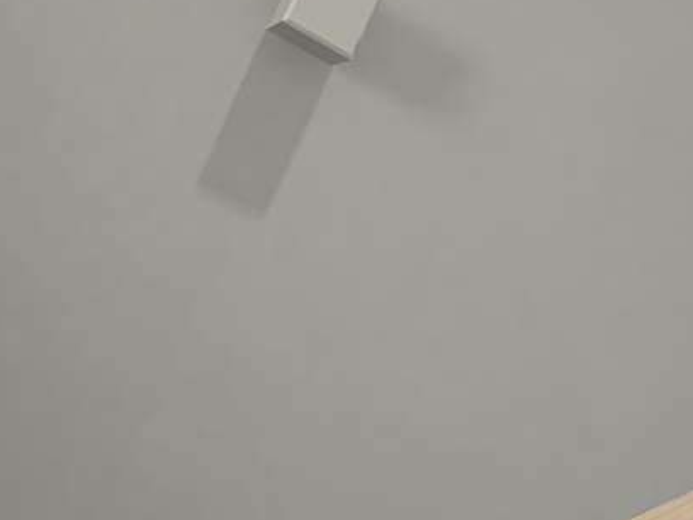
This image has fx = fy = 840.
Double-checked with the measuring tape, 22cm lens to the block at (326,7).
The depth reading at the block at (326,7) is 22cm.
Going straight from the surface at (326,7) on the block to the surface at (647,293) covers 14.9cm.
